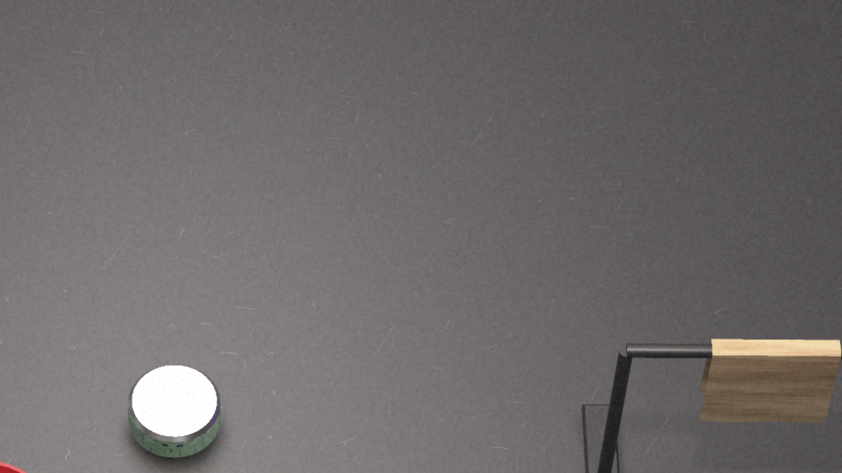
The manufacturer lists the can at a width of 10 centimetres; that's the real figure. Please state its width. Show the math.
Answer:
Actual span: about 10.0 cm (from the question)
There's nothing to calculate: the width is 10.0 cm.
